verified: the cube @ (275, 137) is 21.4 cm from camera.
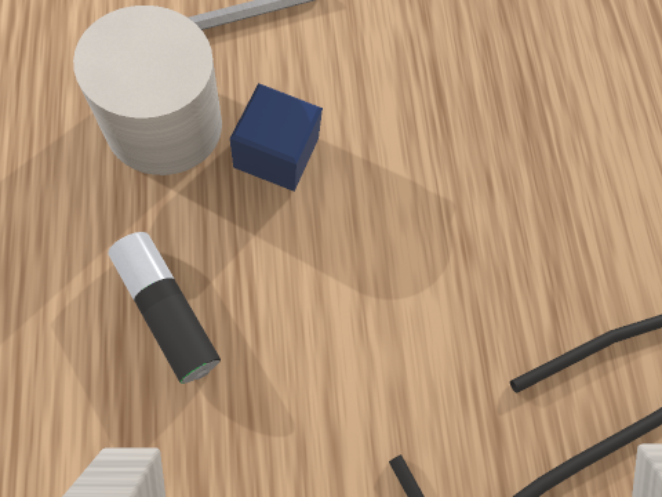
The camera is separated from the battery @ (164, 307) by 20.1 cm.
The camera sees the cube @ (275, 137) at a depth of 21.4 cm.
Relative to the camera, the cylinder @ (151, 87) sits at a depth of 20 cm.
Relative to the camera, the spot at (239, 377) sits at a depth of 21 cm.
